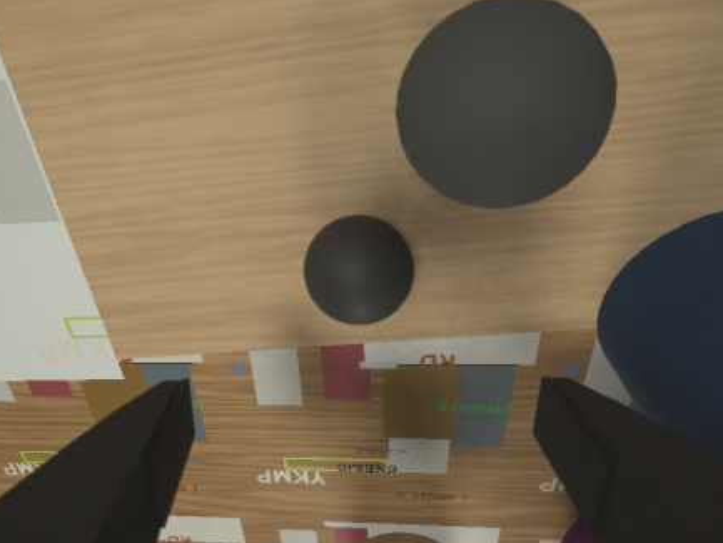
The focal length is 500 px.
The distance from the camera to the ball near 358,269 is 6.4 inches.
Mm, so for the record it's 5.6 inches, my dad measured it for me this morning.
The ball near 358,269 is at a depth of 5.6 inches.
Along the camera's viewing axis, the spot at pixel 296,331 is 7.7 inches out.
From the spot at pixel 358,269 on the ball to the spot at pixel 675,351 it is 3.6 inches.
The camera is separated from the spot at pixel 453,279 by 7.2 inches.
